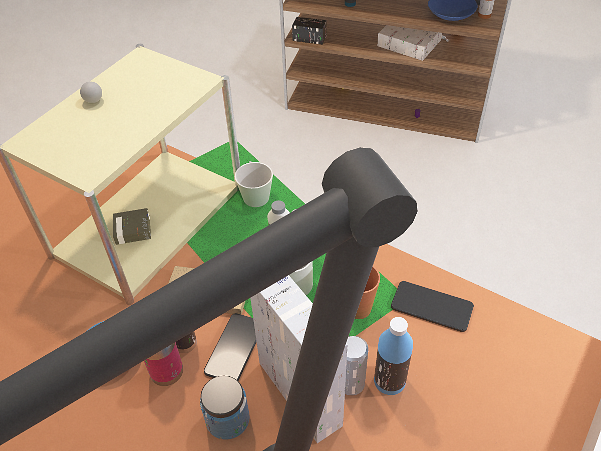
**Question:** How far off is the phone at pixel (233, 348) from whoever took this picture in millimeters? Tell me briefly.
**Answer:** 1294 millimetres.

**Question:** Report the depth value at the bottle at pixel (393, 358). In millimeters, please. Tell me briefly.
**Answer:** 1128 millimetres, roughly.

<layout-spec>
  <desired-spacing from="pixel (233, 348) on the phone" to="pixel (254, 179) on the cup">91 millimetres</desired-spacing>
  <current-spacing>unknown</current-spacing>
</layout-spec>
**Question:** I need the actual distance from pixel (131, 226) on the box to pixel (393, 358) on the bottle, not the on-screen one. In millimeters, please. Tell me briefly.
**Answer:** Roughly 684 millimetres.

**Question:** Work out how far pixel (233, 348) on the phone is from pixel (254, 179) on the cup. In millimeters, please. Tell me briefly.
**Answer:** roughly 462 millimetres

